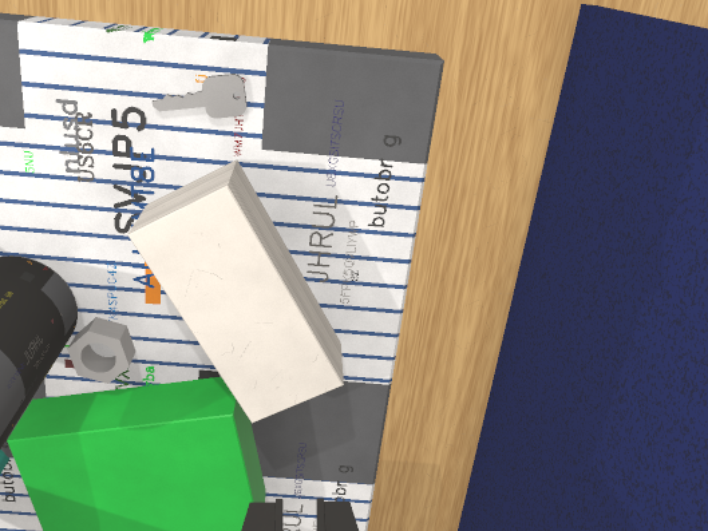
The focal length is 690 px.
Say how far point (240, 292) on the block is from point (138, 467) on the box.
13.5 cm
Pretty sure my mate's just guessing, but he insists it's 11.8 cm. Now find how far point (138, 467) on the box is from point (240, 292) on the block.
13.5 cm
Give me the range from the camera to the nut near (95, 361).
40.9 cm
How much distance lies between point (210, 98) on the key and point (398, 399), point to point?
89.6 cm
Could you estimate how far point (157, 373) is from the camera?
42.4 cm
